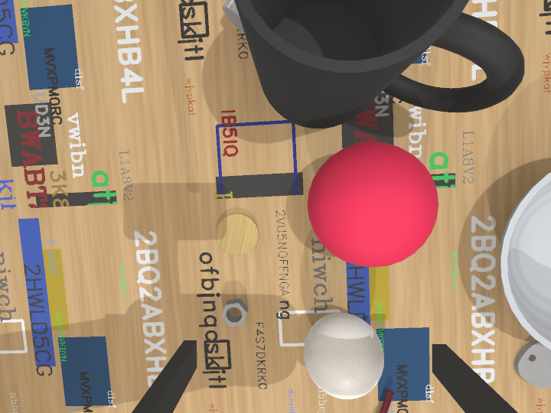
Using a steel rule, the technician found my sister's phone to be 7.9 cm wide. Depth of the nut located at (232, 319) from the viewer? 18 cm
